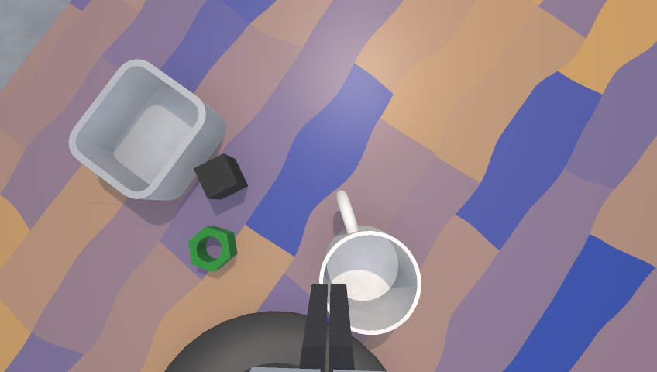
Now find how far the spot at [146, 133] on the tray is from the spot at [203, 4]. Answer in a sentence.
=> The vector from the spot at [146, 133] on the tray to the spot at [203, 4] has a length of 156 mm.
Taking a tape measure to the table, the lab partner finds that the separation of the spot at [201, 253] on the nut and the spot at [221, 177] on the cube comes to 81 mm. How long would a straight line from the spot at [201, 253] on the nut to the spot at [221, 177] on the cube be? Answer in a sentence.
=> The distance from the spot at [201, 253] on the nut to the spot at [221, 177] on the cube is 81 mm.
